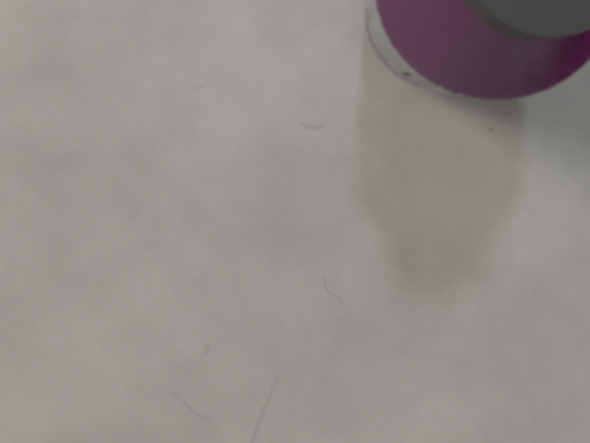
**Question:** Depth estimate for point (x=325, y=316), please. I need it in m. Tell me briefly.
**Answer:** About 0.299 m from the camera.

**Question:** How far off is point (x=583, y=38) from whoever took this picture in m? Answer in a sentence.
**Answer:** The depth is 0.159 m.

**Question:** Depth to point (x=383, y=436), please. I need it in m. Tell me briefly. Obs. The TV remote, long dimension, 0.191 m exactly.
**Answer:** Estimated at 0.306 m.

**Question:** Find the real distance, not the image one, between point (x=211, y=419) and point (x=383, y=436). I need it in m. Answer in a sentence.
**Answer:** They're about 0.062 m apart.

